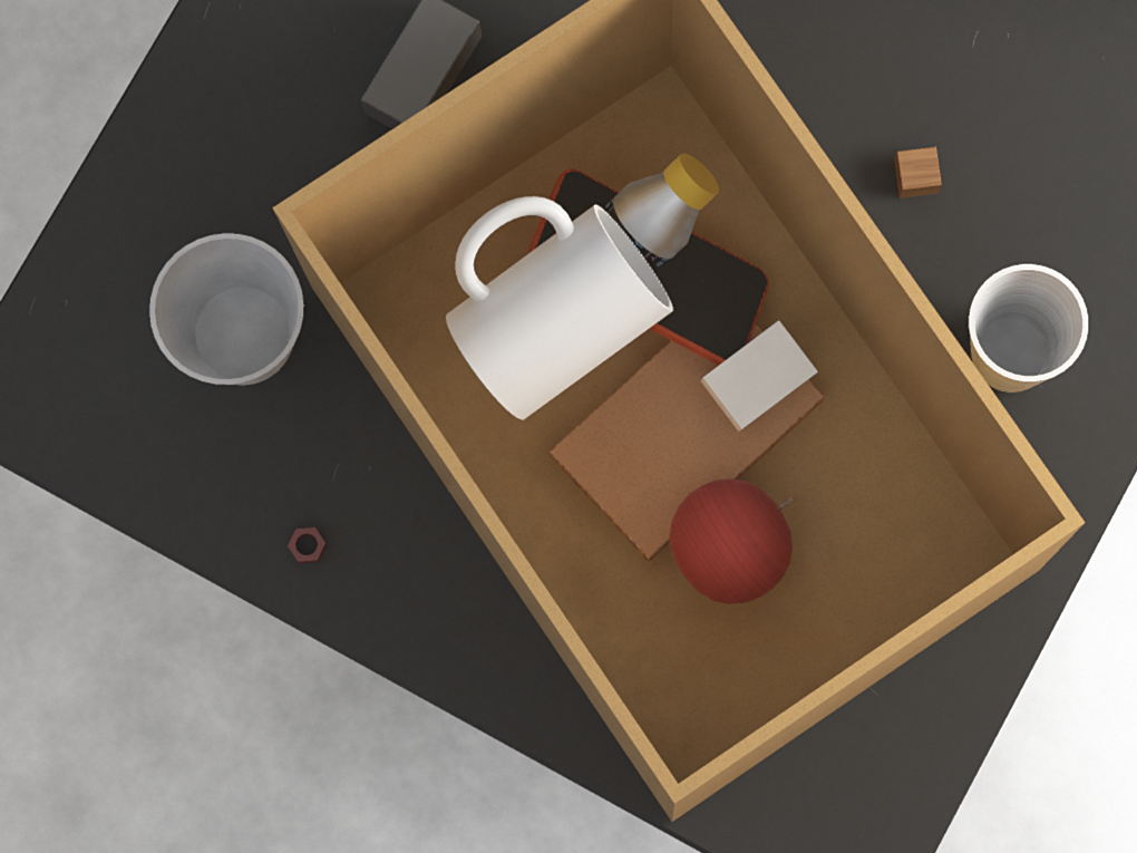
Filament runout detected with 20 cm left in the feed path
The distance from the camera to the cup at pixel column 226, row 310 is 205 cm.
